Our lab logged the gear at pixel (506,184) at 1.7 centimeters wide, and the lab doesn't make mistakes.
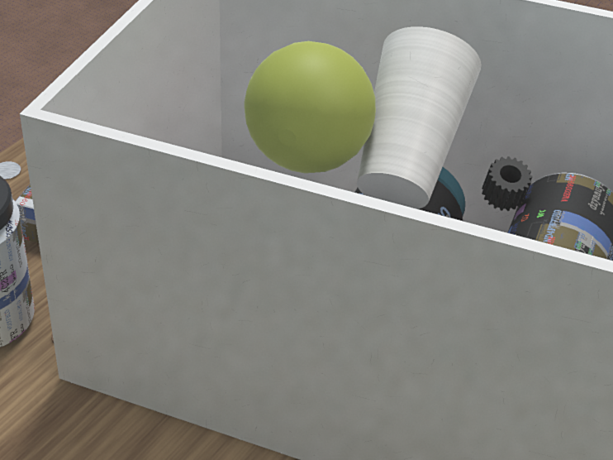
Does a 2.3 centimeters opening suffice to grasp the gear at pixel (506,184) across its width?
Yes.
